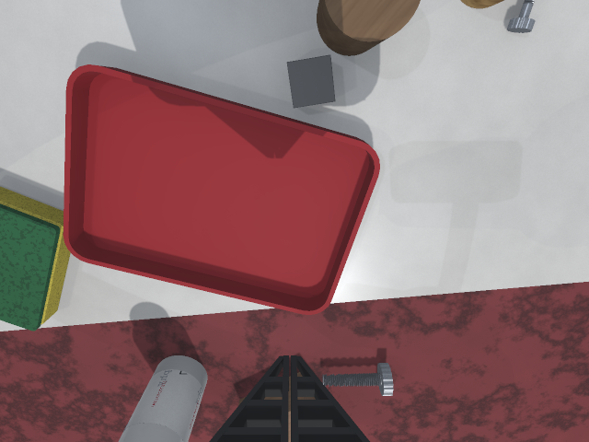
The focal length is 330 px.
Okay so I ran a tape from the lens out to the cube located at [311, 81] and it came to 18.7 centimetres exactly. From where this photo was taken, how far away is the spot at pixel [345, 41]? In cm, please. 15.9
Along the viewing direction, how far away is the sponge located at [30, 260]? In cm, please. 23
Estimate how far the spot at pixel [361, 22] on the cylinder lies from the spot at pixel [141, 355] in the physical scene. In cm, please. 30.3
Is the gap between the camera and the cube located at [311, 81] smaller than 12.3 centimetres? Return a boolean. false
